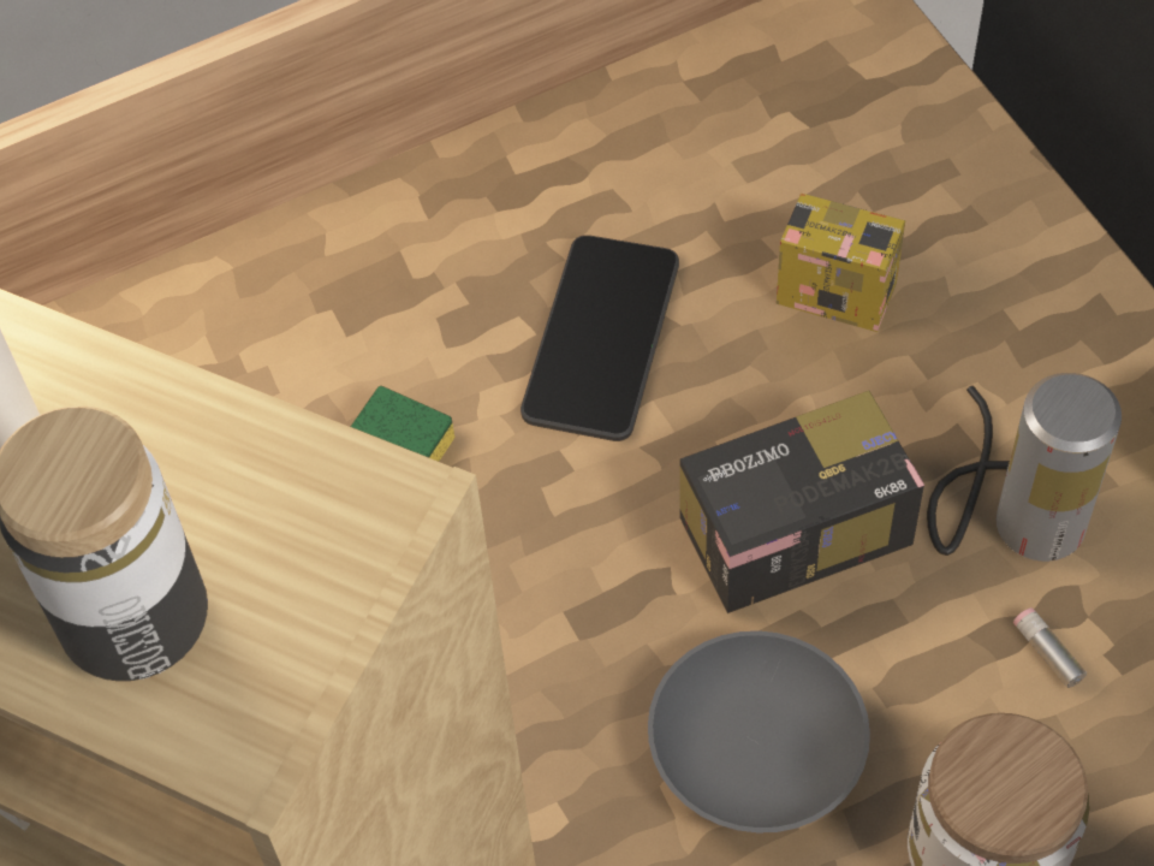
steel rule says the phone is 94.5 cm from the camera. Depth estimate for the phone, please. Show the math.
Distance from the camera = 94.5 cm (from the question)
There's nothing to calculate: the depth is 94.5 cm.
